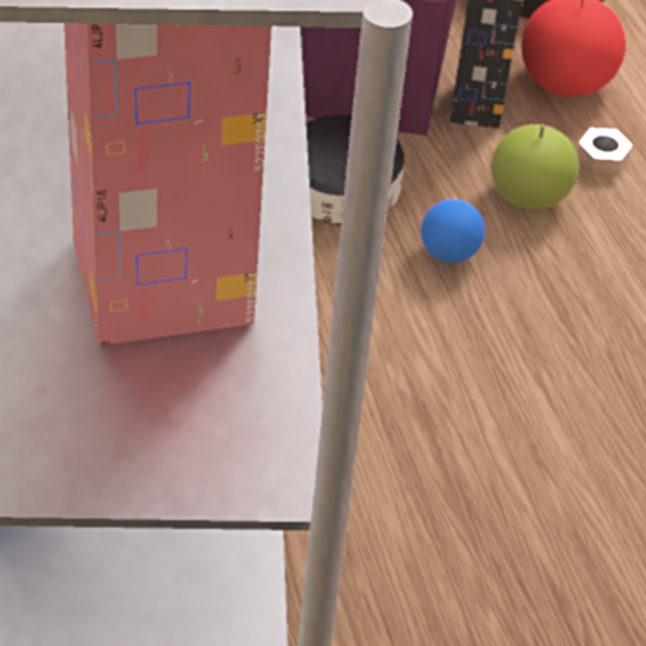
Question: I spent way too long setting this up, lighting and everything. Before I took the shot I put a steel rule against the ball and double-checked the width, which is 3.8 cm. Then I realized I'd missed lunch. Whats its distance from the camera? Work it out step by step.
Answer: Actual span: about 3.8 cm (as stated)
Edge pixels: (420, 231), (483, 231)
Span in pixels = 483 - 420 = 63 px
Focal length: about 1790 px
Distance from the camera = focal length * actual span / span in pixels = 1790 * 3.8 / 63 = 108.0 cm
